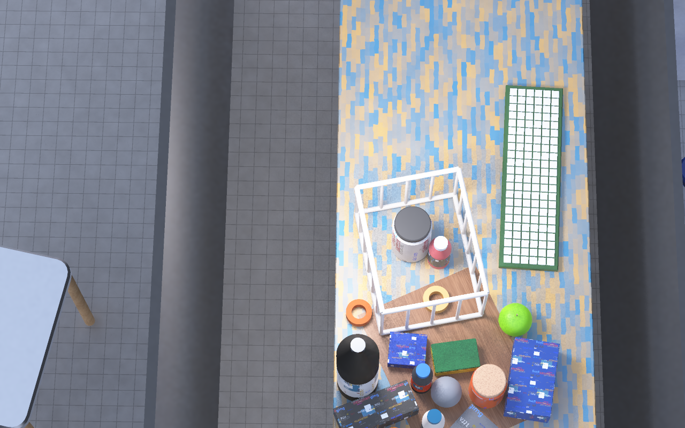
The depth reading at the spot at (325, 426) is 4.6 m.
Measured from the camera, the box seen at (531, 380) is 3.7 m away.
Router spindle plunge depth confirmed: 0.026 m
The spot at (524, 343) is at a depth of 3.7 m.
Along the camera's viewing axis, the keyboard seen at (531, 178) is 3.9 m out.
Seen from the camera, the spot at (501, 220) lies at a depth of 3.9 m.
